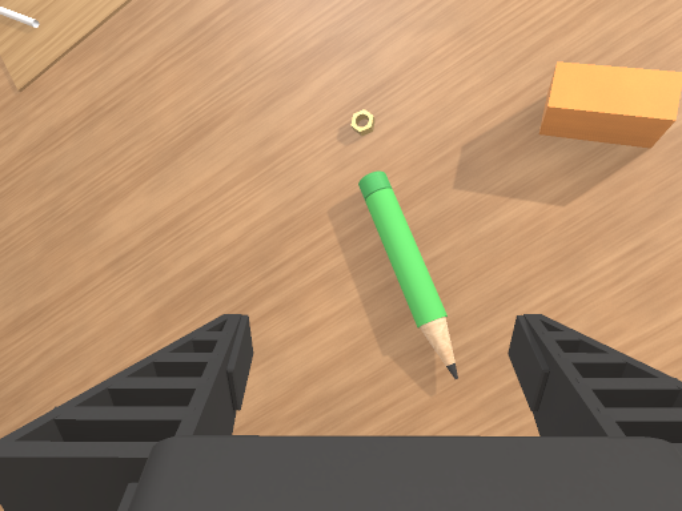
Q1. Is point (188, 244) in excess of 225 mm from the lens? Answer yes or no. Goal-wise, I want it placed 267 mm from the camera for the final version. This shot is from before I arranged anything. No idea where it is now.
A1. yes

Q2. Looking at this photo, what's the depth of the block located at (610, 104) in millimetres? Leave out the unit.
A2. 240

